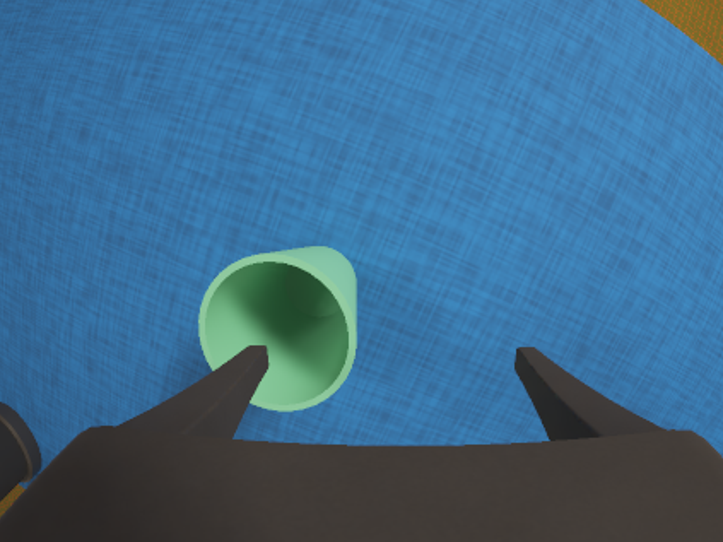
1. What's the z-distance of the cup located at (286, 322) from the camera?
Approx. 24 centimetres
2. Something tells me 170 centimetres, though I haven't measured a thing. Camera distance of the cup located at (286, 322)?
Approx. 24 centimetres
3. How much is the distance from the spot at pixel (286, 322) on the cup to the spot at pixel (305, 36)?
Approx. 17.4 centimetres
